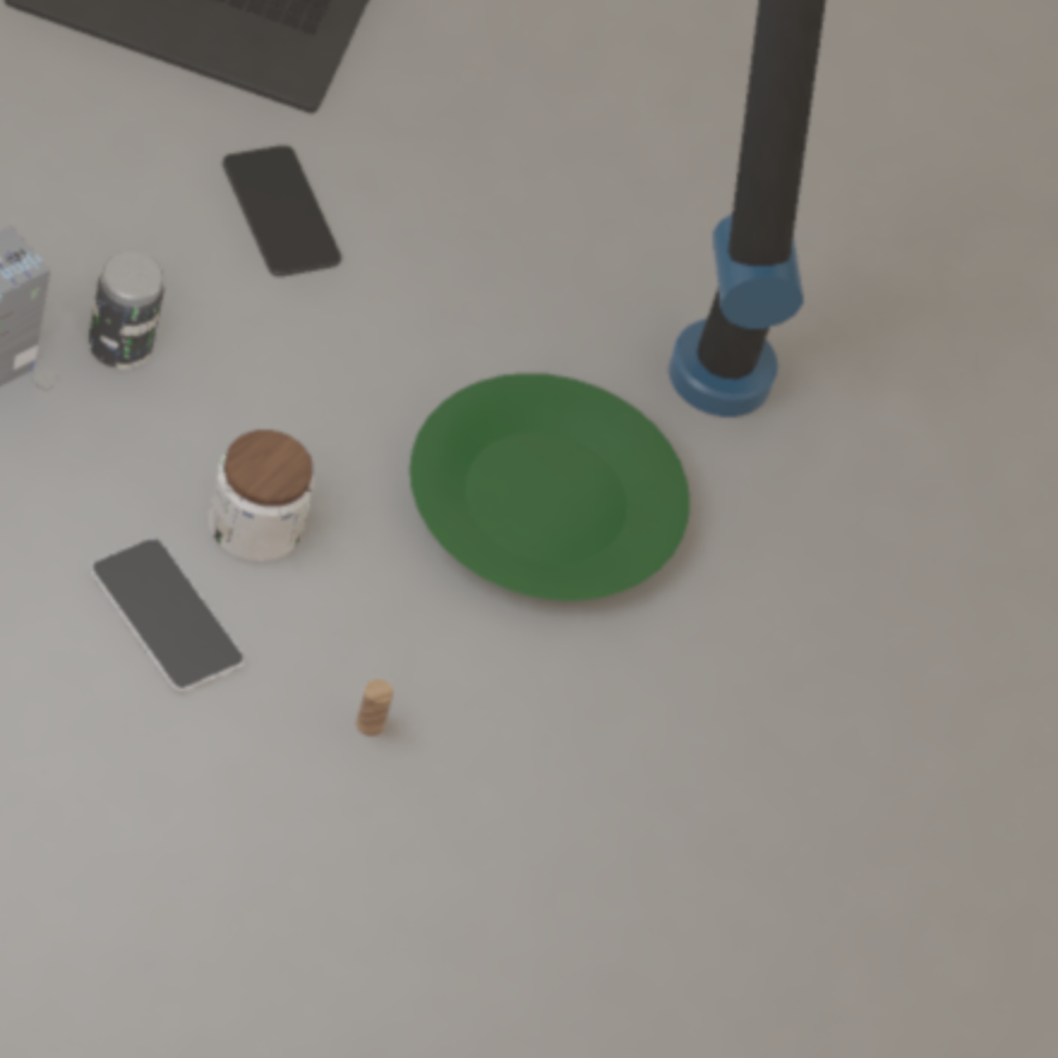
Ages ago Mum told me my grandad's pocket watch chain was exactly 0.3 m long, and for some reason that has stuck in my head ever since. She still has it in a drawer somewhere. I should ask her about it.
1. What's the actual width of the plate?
0.3 m.
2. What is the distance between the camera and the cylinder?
4.4 m.
